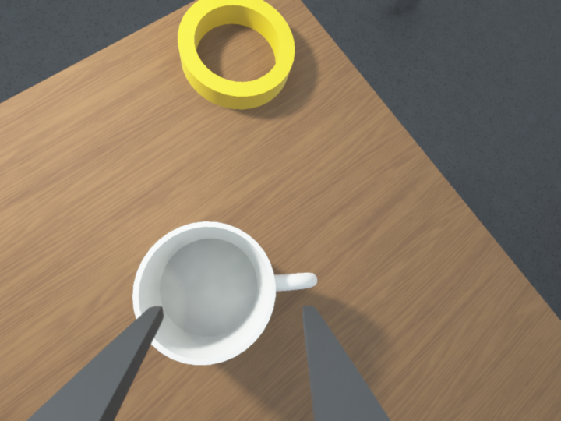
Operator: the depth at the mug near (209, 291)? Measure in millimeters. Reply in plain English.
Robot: The mug near (209, 291) sits about 277 millimeters away.
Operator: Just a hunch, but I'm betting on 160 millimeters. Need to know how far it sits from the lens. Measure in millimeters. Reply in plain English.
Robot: That's 277 millimeters.
